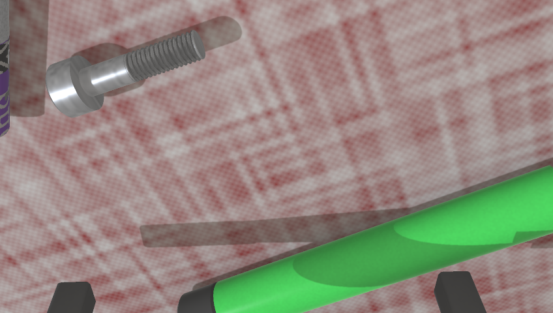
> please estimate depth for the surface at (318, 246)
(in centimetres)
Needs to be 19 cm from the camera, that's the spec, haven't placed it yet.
14
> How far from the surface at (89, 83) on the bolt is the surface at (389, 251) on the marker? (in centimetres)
7.8
